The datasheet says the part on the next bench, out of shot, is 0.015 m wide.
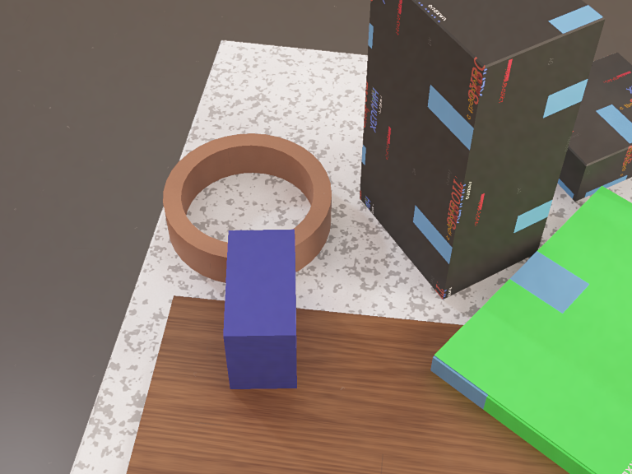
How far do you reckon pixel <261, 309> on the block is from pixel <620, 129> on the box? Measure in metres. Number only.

0.25

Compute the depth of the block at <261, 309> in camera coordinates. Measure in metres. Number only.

0.46

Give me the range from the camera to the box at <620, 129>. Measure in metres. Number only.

0.57

